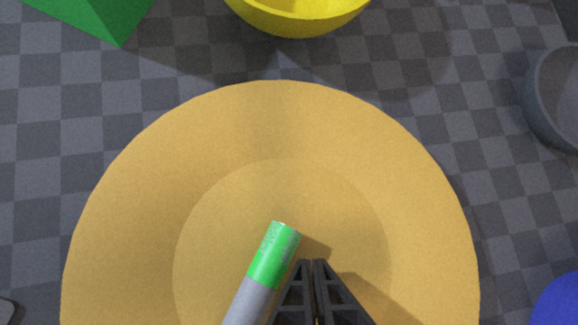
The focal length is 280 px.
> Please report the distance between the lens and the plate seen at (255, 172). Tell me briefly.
The plate seen at (255, 172) has a depth from the camera of 17.1 centimetres.
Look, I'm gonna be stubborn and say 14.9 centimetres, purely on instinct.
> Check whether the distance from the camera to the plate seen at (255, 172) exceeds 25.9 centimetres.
No.
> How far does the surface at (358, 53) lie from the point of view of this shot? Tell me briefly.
The surface at (358, 53) has a depth from the camera of 20.6 centimetres.
